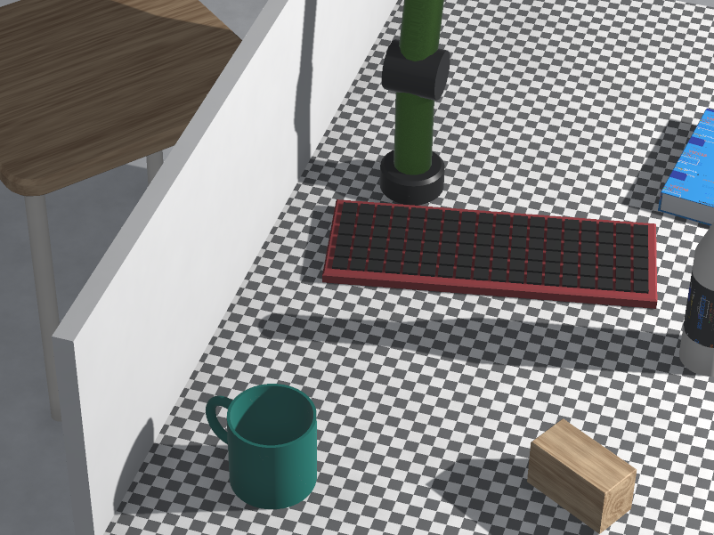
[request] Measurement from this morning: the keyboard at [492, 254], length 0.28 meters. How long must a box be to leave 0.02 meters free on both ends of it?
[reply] That would be 0.32 meters.
